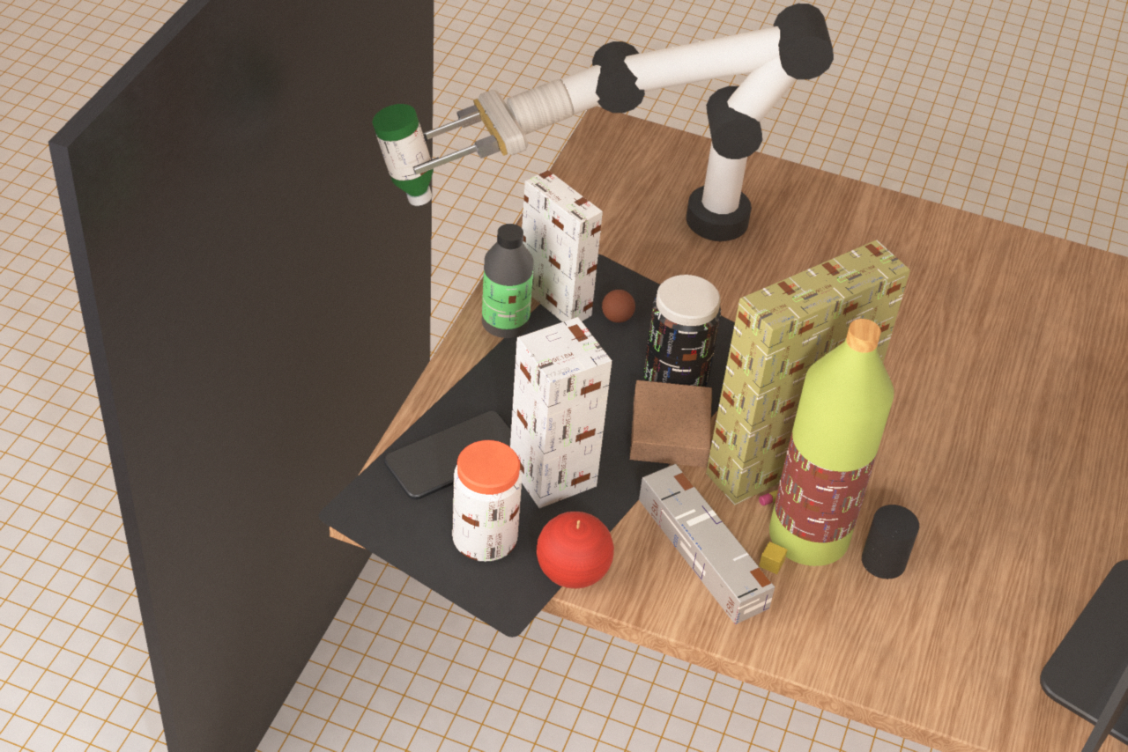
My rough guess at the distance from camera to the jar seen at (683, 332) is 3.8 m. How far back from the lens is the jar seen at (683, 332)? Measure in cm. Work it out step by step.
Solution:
Real span ≈ 7.5 cm
Edges: (650, 325), (717, 334)
Apparent span = √((717 - 650)² + (334 - 325)²) = 68 px
Focal length ≈ 1690 px
Depth = focal length × real span / apparent span = 1690 × 7.5 / 68 = 186.4 cm
